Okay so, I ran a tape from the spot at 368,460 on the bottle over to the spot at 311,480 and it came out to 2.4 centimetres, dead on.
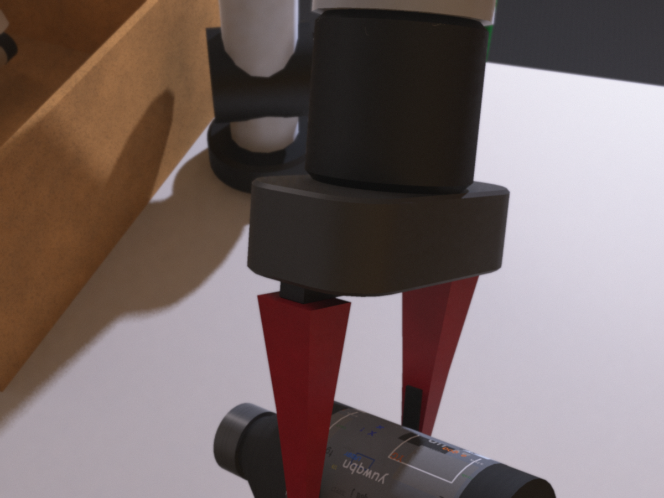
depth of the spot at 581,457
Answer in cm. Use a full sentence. The z-distance from the camera to the spot at 581,457 is 69.6 centimetres.
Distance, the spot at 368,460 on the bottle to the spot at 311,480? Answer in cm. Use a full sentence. A straight line from the spot at 368,460 on the bottle to the spot at 311,480 would be 2.4 centimetres long.
